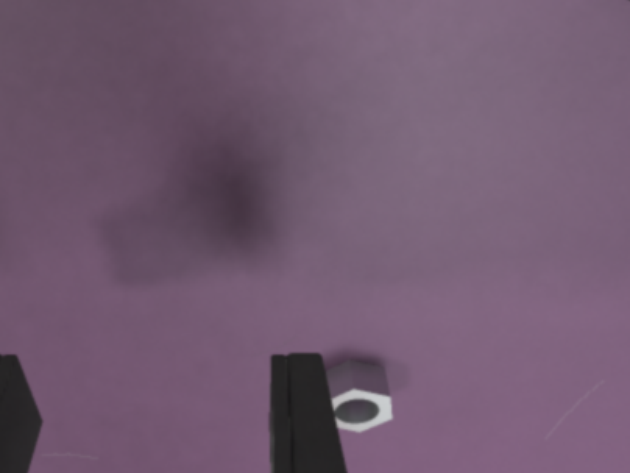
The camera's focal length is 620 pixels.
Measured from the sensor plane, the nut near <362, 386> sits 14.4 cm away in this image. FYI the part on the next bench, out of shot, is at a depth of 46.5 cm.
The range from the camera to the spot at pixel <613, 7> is 9.6 cm.
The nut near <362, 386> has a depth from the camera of 14.4 cm.
